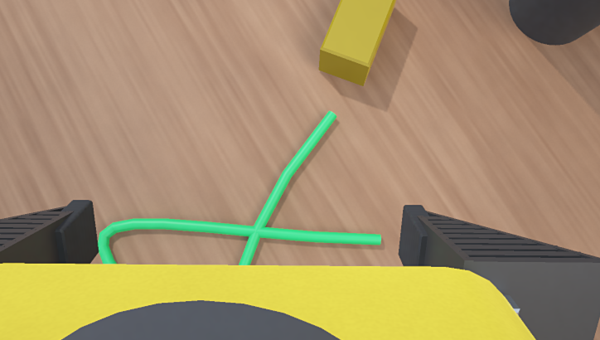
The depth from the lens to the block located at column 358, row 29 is 25 cm.
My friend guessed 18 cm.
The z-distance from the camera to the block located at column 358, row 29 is 25 cm.
